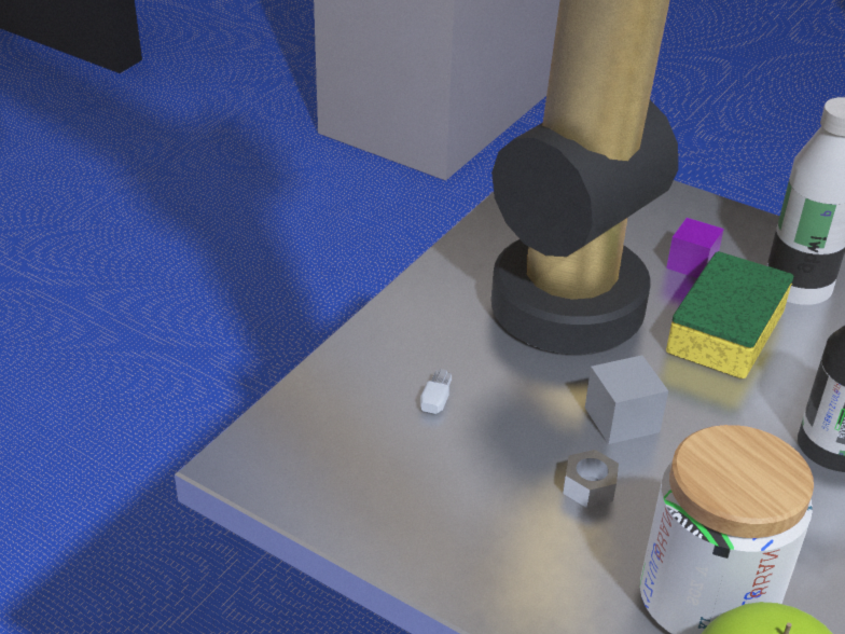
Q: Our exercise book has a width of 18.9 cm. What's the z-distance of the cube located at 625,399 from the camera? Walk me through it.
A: True size ≈ 5.9 cm
Endpoints: (585, 408), (667, 390)
Size in pixels = √((667 - 585)² + (408 - 390)²) = 84 px
Focal length ≈ 1280 px
Depth = focal length · true size / size in pixels = 1280 · 5.9 / 84 = 89.9 cm
